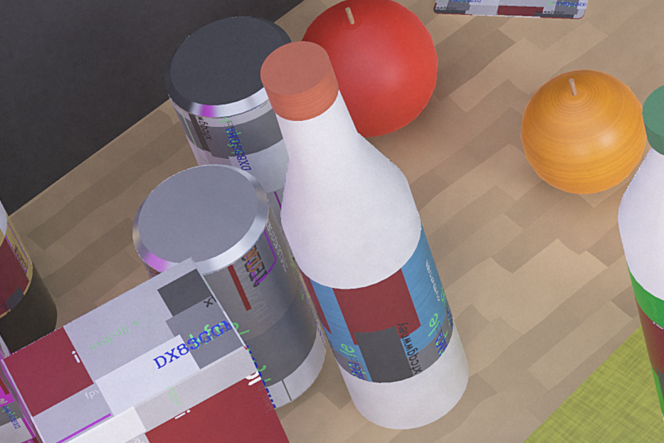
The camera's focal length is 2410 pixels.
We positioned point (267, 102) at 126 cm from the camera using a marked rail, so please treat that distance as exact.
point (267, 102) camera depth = 126 cm
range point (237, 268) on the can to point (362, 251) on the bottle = 8 cm
